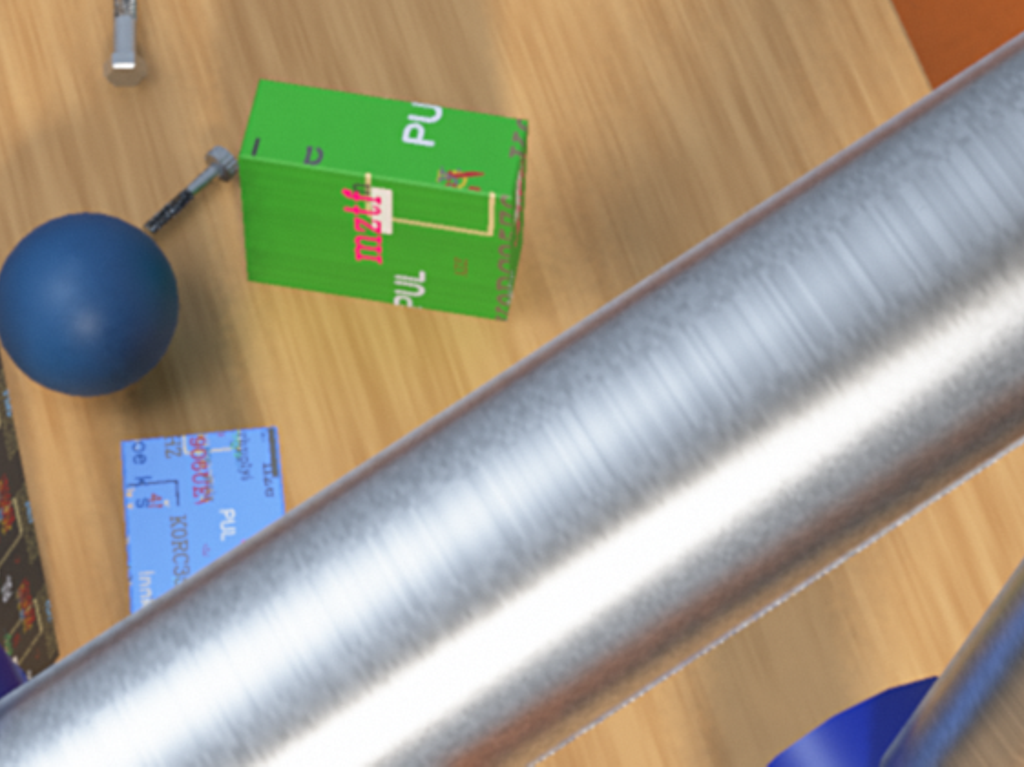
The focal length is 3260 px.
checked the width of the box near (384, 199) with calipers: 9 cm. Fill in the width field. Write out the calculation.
Physical span ≈ 9.0 cm (from the question)
Answer: 9.0 cm
